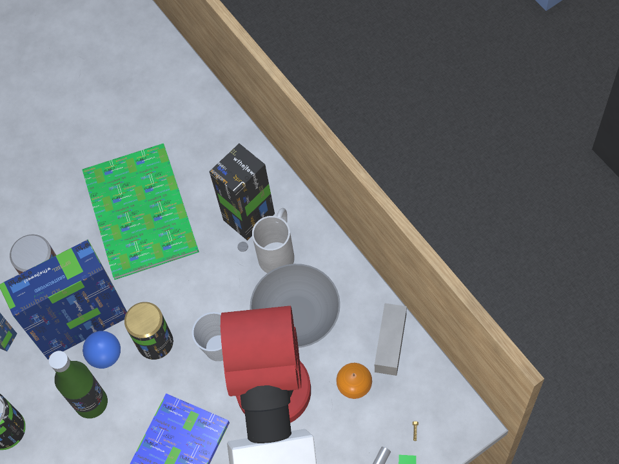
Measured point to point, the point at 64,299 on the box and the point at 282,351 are 42 centimeters apart.
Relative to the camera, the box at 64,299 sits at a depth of 198 centimeters.
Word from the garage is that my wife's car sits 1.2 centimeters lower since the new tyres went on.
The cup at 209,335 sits 212 centimeters from the camera.
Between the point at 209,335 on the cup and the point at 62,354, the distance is 31 centimeters.
